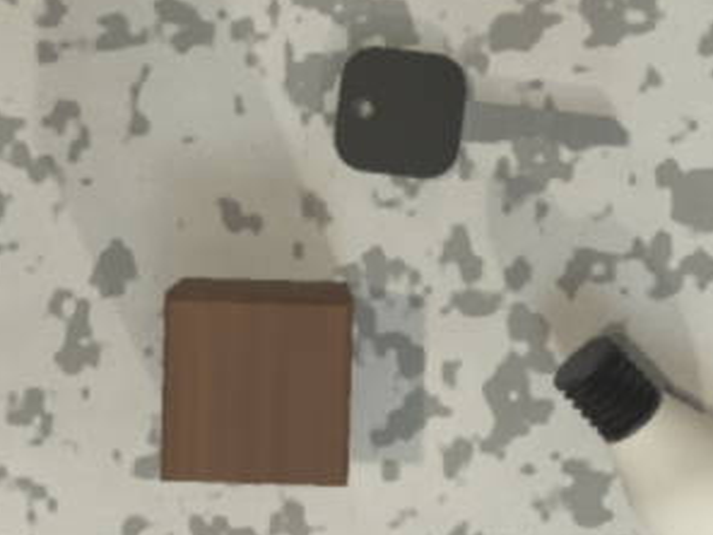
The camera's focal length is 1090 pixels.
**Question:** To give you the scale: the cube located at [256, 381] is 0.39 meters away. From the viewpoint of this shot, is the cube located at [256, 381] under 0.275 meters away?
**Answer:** No

